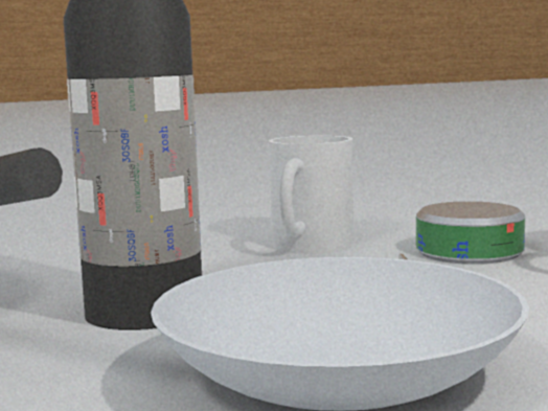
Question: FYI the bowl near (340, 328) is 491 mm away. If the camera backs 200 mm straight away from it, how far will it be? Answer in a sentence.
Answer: That comes to 691 mm.

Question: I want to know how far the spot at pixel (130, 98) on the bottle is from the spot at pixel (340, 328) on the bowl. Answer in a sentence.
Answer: From the spot at pixel (130, 98) on the bottle to the spot at pixel (340, 328) on the bowl it is 178 mm.

